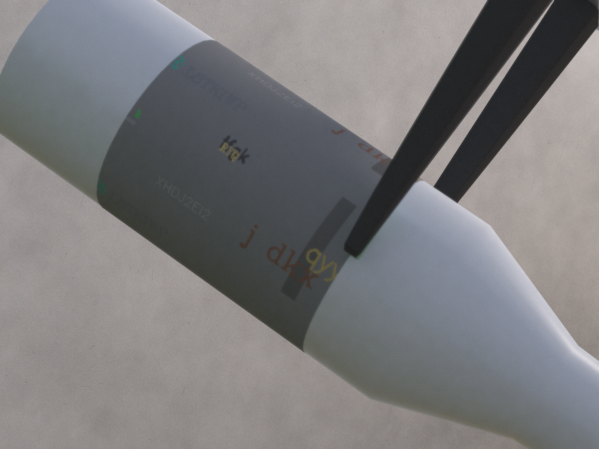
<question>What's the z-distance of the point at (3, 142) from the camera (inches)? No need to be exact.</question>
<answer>Around 28 inches.</answer>
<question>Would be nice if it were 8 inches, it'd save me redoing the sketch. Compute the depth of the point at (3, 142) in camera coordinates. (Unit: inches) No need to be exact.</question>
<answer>About 28 inches.</answer>
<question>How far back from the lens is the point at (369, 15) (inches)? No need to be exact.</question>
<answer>It's about 33 inches away.</answer>
